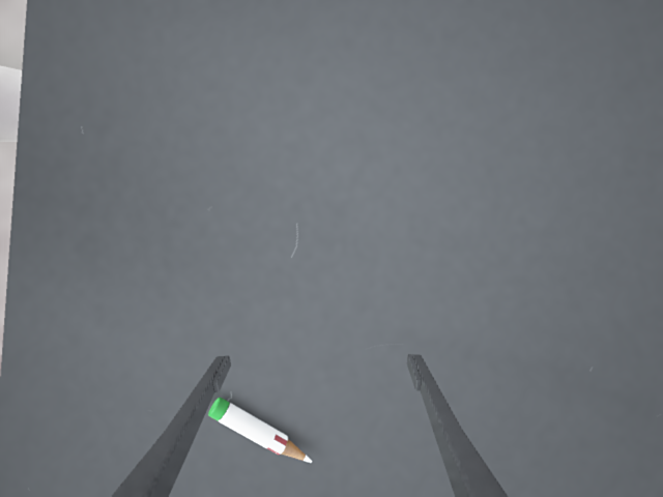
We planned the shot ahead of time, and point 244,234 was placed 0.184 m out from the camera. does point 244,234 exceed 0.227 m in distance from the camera No.
